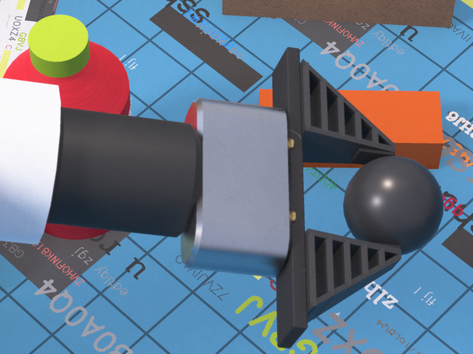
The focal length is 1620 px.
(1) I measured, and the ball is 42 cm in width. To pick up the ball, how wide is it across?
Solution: 42 cm can't be right. It looks like about 42 mm.
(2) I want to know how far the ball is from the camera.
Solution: About 672 mm
